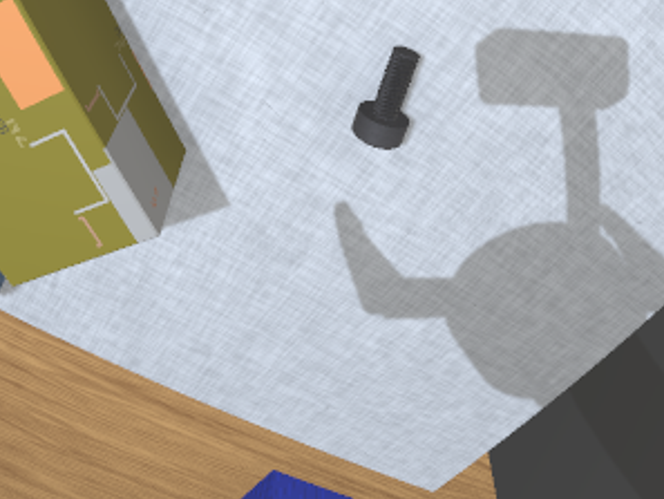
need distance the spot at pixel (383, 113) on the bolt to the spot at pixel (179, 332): Taking depth into account, the spot at pixel (383, 113) on the bolt and the spot at pixel (179, 332) are 0.176 metres apart.
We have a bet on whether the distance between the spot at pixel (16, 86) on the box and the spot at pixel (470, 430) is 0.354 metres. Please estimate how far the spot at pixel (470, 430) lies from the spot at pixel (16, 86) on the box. The segment joining the spot at pixel (16, 86) on the box and the spot at pixel (470, 430) has a length of 0.343 metres.
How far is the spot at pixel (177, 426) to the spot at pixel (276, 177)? The direct distance between the spot at pixel (177, 426) and the spot at pixel (276, 177) works out to 1.65 metres.
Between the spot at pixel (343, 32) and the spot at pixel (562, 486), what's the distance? The segment joining the spot at pixel (343, 32) and the spot at pixel (562, 486) has a length of 0.373 metres.
